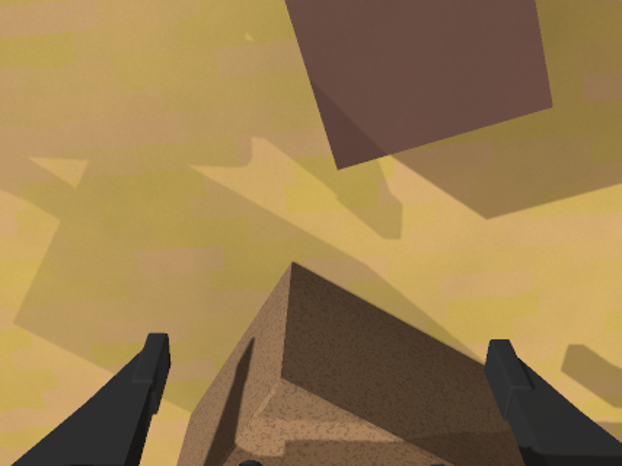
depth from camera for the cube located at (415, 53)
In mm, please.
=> 134 mm
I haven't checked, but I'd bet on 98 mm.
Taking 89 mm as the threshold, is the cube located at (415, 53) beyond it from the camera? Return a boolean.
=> true
